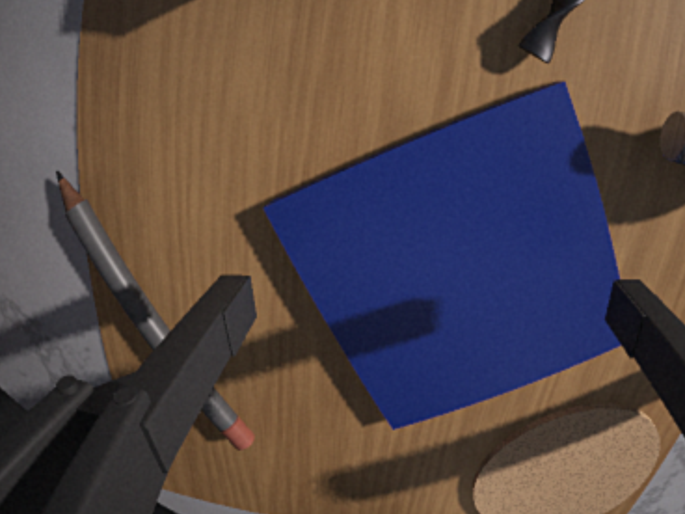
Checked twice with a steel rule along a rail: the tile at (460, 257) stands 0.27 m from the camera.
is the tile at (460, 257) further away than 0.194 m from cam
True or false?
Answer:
True.
